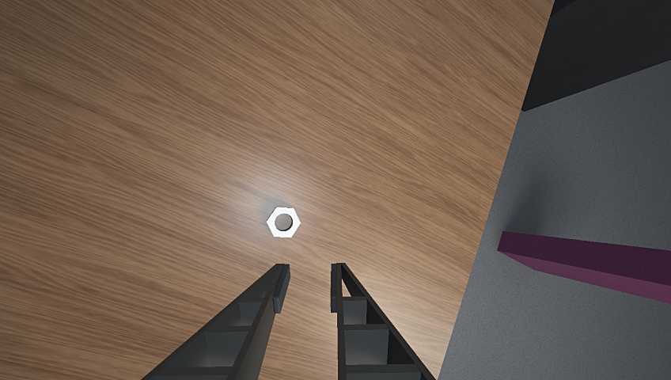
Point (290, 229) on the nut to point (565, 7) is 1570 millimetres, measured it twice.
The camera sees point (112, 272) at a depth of 225 millimetres.
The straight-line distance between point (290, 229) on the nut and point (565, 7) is 1570 millimetres.
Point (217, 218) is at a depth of 254 millimetres.
